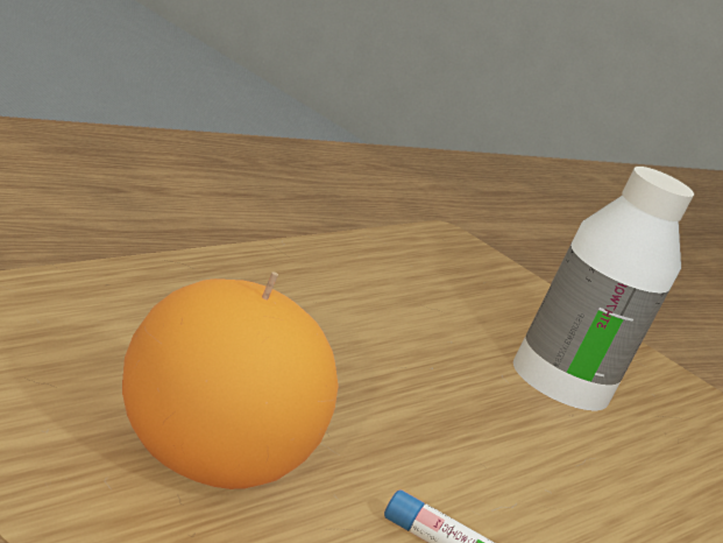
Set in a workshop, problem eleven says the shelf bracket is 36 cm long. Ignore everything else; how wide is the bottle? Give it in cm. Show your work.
Distance: about 81.2 cm
Edges: (561, 262), (658, 310)
Span in the image = sqrt((658 - 561)^2 + (310 - 262)^2) = 108 px
Focal length: about 1700 px
True span = distance * span in the image / focal length = 81.2 * 108 / 1700 = 5.2 cm
